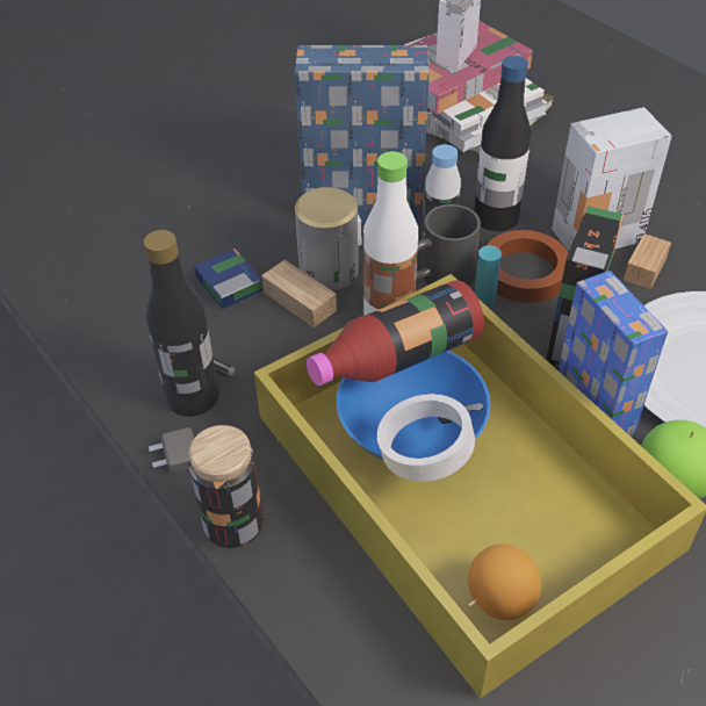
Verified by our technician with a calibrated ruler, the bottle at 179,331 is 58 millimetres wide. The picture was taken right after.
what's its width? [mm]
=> 58
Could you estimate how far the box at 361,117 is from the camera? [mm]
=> 1163
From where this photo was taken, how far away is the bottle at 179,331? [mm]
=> 969
